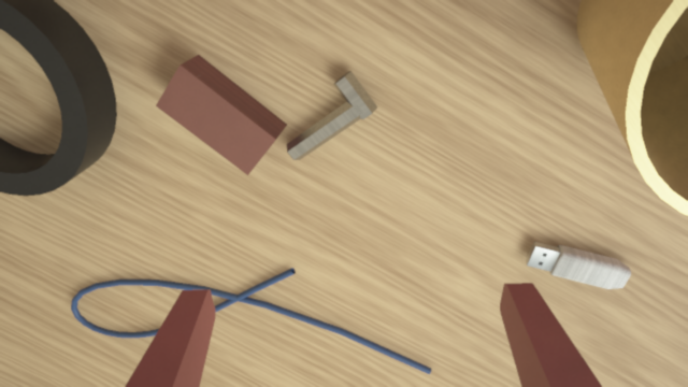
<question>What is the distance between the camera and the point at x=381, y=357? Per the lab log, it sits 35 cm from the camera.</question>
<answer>35 cm</answer>
